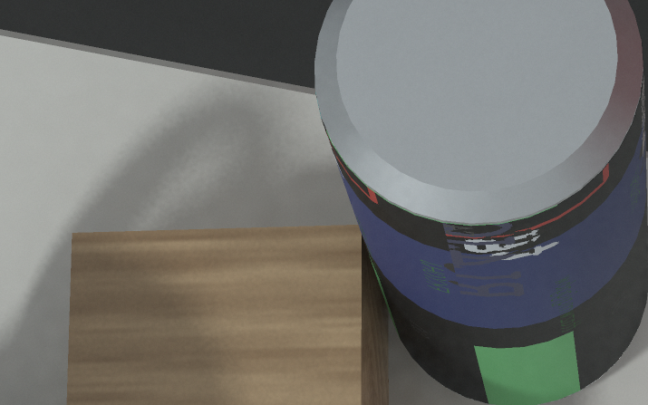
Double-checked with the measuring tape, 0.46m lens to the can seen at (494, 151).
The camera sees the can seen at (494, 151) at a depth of 0.46m.
